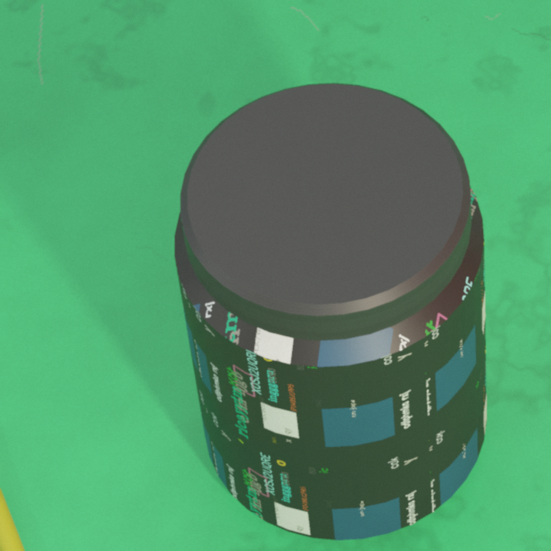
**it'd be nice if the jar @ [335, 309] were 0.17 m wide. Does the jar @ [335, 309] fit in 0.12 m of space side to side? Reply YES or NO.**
YES.

